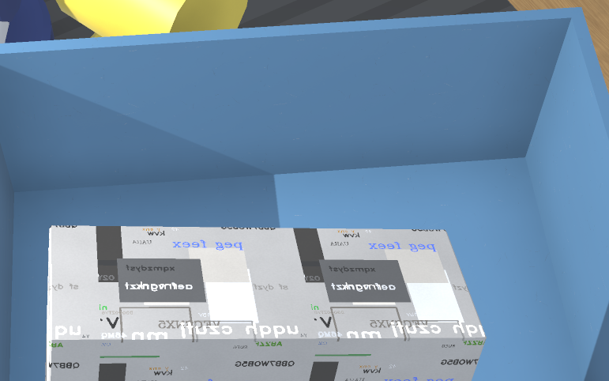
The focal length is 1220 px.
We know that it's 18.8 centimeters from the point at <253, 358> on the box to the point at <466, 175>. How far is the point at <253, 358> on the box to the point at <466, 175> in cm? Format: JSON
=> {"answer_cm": 18.8}
